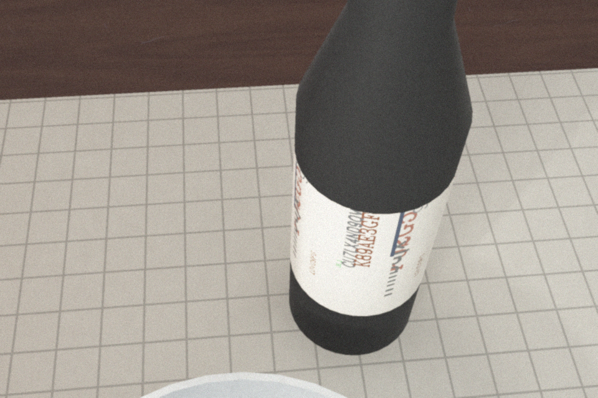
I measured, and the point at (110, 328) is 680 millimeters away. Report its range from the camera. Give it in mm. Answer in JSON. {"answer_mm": 680}
